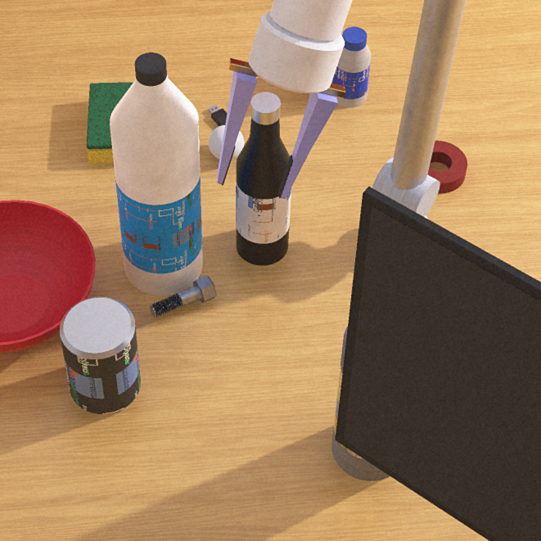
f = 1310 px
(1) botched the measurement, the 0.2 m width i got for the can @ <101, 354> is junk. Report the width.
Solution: It's about 0.07 m across.
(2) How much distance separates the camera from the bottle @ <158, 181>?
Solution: It's roughly 1.3 m from the lens.
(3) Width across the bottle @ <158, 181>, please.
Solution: Just about 0.08 m.
